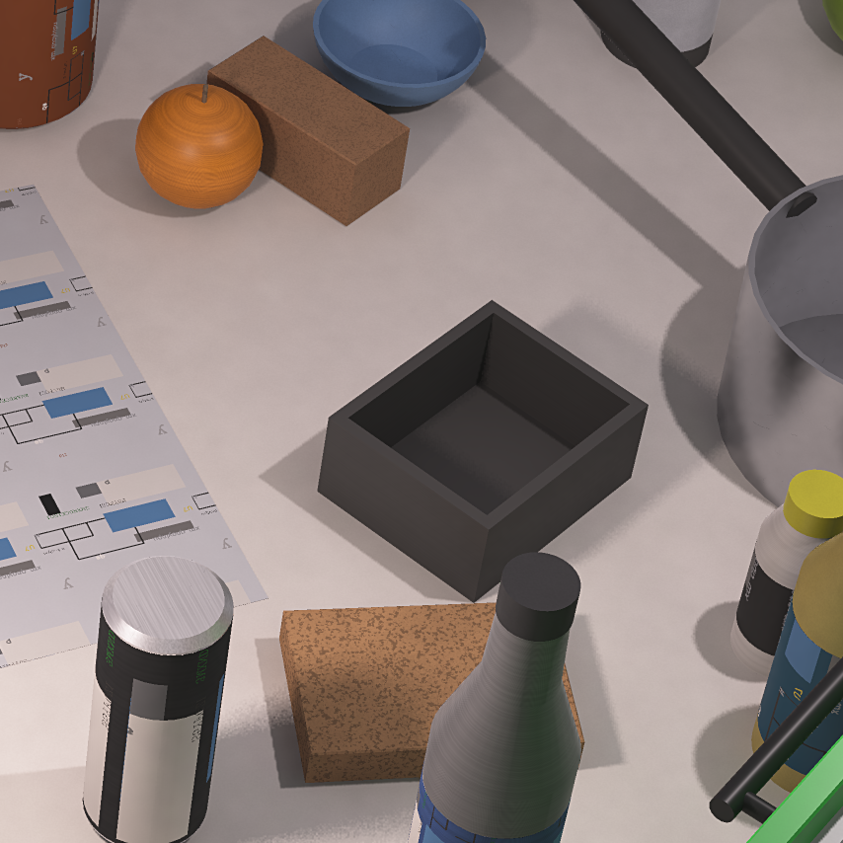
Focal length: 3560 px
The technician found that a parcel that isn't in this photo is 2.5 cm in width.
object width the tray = 13 cm
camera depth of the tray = 170 cm
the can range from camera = 143 cm
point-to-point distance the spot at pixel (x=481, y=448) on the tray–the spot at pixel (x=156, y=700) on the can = 31 cm
